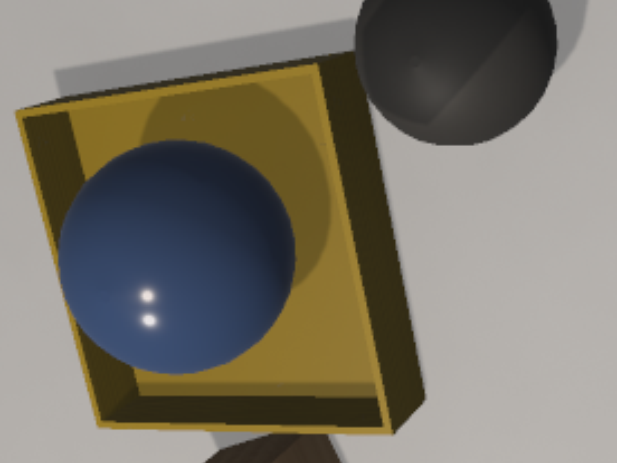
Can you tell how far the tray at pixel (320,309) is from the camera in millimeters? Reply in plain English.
It's about 294 mm away.
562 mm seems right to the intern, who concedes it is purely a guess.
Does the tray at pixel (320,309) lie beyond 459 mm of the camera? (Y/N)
N
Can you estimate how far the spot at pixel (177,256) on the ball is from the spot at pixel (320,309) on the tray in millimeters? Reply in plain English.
I get 59 mm.
